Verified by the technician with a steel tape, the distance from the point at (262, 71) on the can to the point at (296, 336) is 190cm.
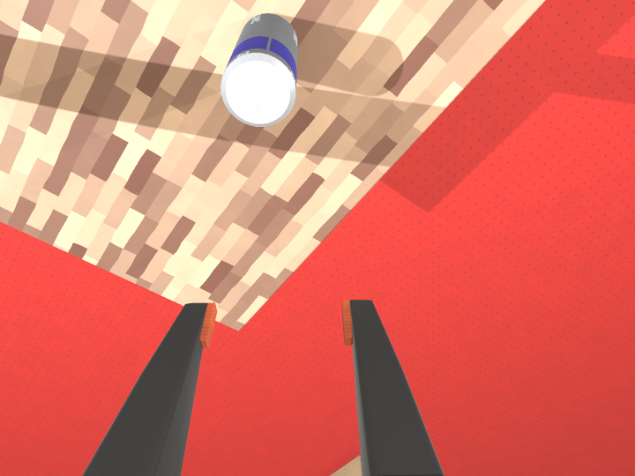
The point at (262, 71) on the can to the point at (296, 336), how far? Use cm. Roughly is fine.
190cm

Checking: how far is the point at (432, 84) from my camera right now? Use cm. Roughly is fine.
63cm

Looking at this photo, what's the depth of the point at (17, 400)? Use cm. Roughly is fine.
248cm

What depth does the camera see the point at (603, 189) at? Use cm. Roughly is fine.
179cm

